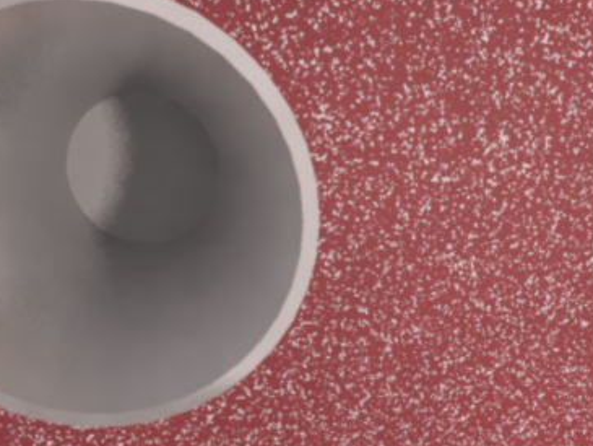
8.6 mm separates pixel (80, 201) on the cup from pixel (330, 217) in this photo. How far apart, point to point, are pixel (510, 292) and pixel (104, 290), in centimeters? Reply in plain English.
About 15.6 centimeters.
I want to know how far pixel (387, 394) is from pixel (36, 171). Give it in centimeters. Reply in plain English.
They're about 15.4 centimeters apart.
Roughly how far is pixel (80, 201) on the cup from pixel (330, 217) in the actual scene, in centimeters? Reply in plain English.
That 8.6 mm doesn't fit this picture. I'd estimate 8.6 centimeters.
